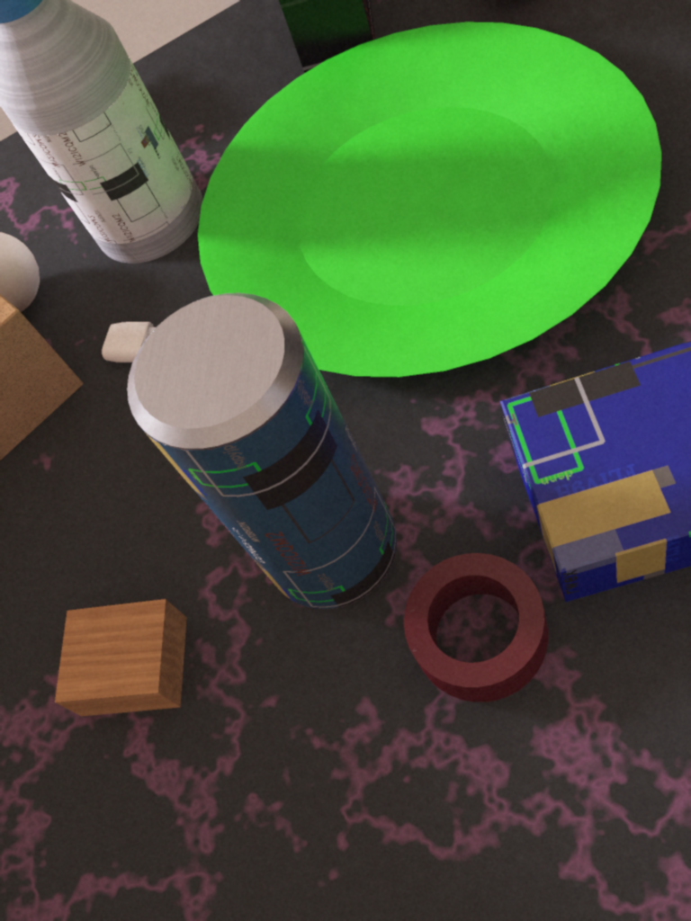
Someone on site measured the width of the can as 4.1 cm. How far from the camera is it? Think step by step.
Actual size = 4.1 cm, as given
Edge pixels: (195, 491), (342, 418)
Size in the image = √((342 - 195)² + (491 - 418)²) = 164 px
Focal length ≈ 960 px
Depth = focal length · actual size / size in the image = 960 · 4.1 / 164 = 24.0 cm
